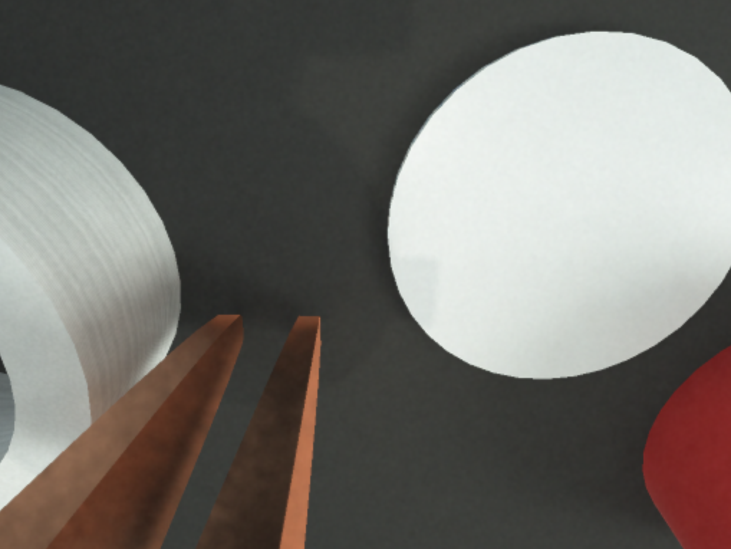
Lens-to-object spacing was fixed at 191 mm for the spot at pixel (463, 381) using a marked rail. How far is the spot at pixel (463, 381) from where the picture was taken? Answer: 191 mm
